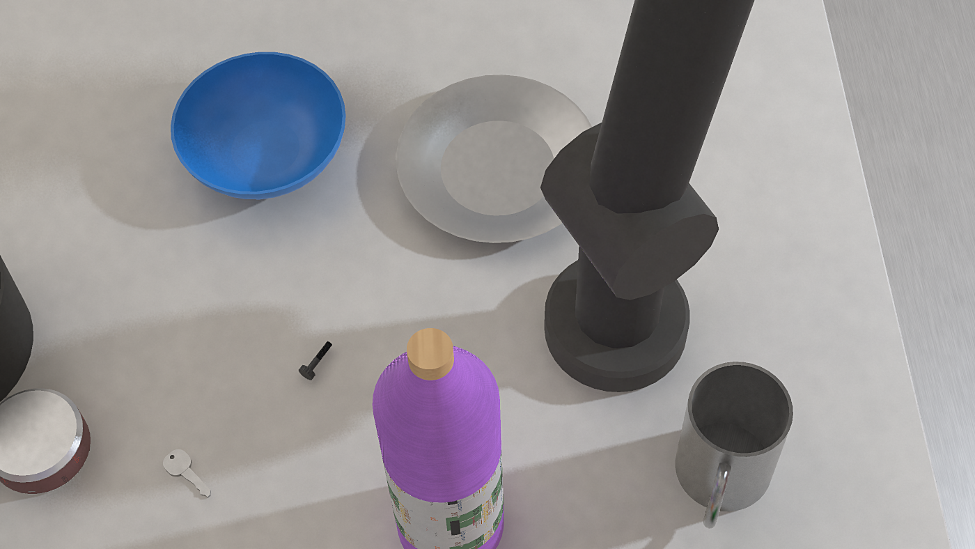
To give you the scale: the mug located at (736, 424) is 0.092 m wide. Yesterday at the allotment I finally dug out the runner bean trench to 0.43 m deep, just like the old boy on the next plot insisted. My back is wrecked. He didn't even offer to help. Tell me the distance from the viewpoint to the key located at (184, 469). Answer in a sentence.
The camera is 1.486 m from the key located at (184, 469).
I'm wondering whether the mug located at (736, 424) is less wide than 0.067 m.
no
